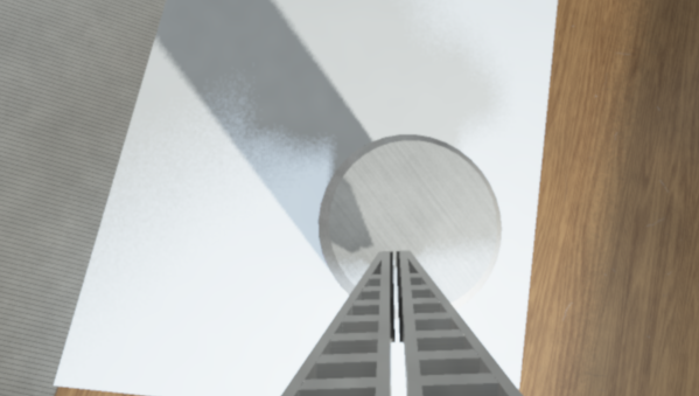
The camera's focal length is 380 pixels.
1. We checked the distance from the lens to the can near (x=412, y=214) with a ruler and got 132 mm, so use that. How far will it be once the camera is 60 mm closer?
72 mm.
